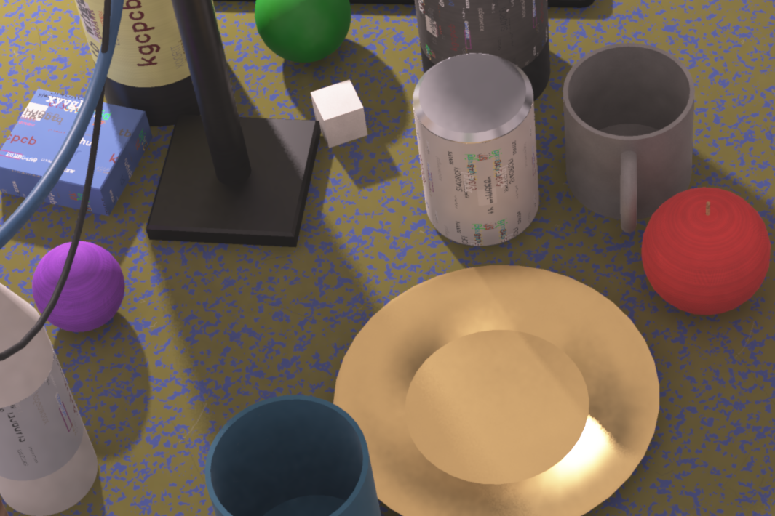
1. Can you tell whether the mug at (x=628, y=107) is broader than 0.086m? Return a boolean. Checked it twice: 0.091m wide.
true
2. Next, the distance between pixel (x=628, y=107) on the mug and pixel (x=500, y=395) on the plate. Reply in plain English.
0.264m
